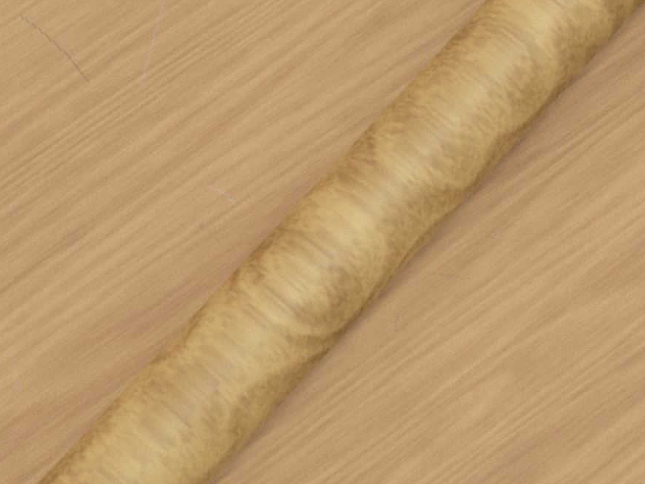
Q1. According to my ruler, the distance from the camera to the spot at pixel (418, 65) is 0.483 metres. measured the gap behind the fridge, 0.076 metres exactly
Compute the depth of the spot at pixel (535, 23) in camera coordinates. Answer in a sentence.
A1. The depth is 0.453 metres.

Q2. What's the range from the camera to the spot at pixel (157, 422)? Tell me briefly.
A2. Depth: 0.421 metres.

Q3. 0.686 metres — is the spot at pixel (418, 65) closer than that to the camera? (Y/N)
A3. Y

